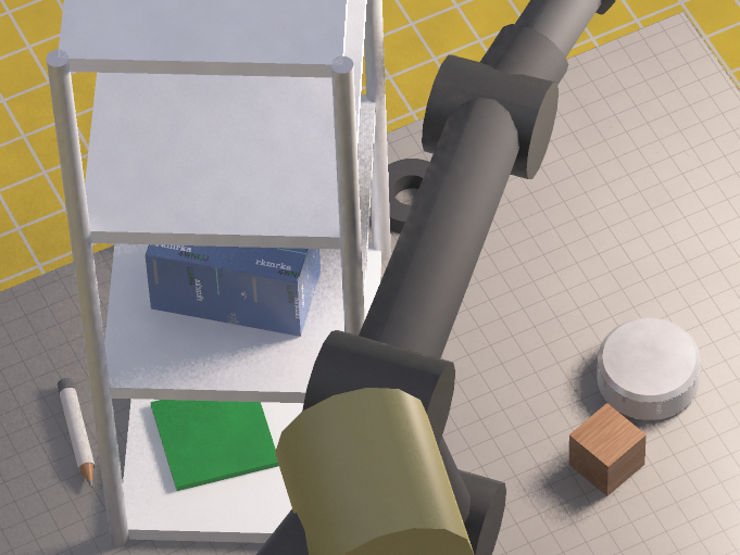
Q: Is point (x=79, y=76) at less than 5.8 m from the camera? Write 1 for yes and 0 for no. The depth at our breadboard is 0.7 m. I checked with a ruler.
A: 1
